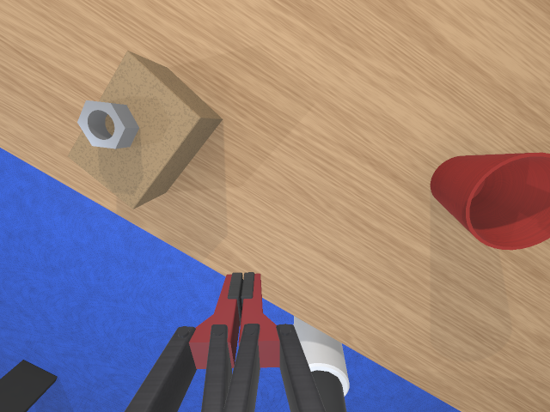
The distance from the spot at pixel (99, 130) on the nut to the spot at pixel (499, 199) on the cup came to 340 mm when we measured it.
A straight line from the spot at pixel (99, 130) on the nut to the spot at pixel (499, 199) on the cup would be 340 mm long.
